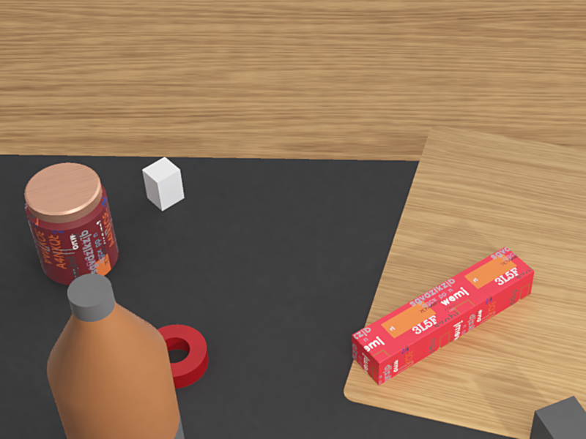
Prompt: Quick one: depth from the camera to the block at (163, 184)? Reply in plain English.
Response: I'd estimate 48.9 in.

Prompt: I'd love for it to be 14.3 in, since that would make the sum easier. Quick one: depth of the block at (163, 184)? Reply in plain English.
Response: The camera is 48.9 in from the block at (163, 184).

